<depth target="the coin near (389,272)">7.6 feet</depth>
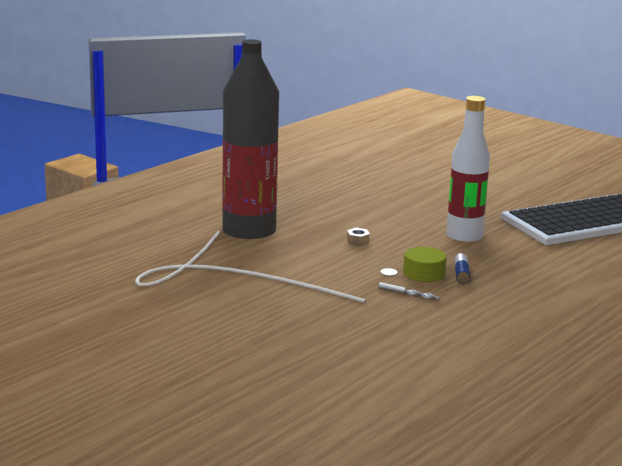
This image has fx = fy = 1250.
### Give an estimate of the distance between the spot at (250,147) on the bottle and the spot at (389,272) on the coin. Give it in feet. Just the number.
1.2

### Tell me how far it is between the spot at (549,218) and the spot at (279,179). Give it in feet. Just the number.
2

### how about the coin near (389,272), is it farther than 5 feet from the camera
yes

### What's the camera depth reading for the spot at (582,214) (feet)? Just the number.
8.5

